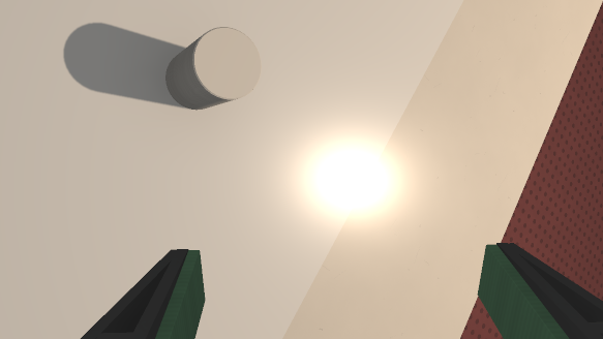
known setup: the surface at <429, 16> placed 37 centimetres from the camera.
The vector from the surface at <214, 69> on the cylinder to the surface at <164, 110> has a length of 6.2 centimetres.
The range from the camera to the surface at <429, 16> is 37 centimetres.
